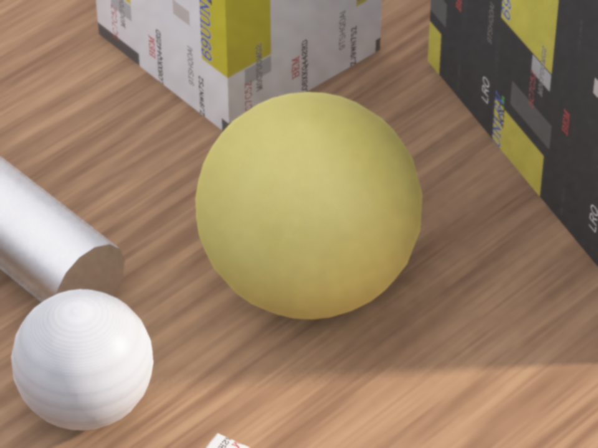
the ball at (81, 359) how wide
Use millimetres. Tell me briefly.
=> Around 39mm across.
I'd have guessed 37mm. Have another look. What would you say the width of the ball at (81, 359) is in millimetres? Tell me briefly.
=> Maybe 39mm.
